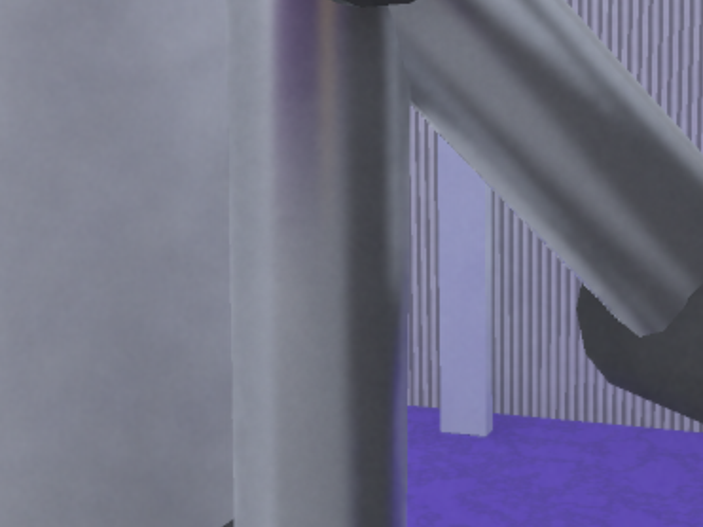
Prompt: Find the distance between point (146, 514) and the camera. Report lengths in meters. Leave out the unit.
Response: 0.883

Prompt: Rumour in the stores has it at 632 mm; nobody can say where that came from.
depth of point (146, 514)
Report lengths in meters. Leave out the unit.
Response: 0.883

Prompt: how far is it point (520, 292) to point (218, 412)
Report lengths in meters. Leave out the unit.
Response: 3.463

